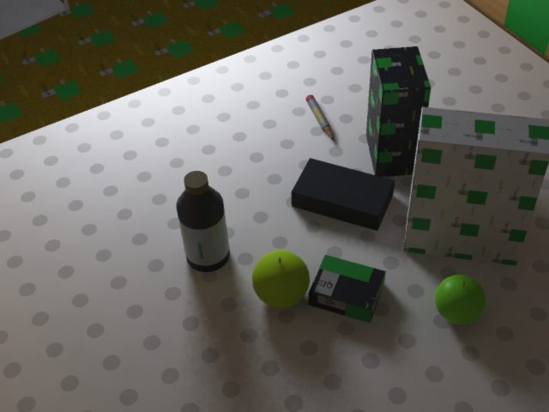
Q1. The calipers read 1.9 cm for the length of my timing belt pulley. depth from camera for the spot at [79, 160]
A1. About 122.7 cm.

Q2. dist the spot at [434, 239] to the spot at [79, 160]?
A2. About 56.6 cm.

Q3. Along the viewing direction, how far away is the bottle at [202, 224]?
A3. About 99.5 cm.

